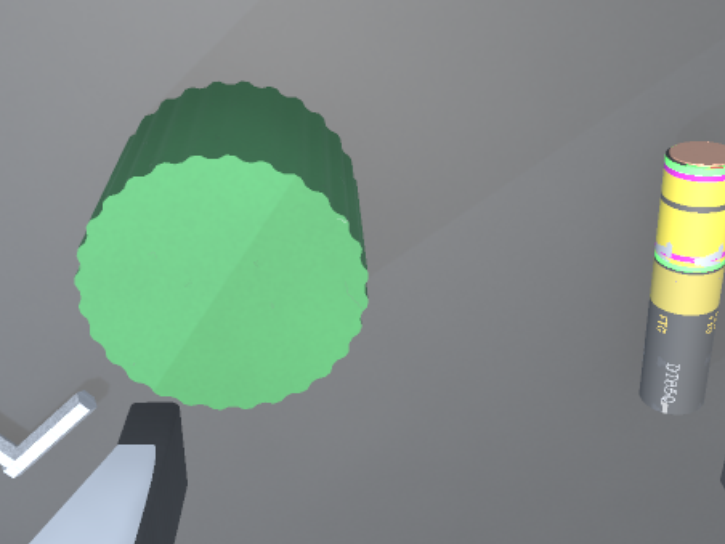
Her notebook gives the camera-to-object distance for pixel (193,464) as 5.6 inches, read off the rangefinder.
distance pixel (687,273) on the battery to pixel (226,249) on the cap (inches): 2.4
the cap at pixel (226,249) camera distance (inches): 3.8
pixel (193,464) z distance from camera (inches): 5.6
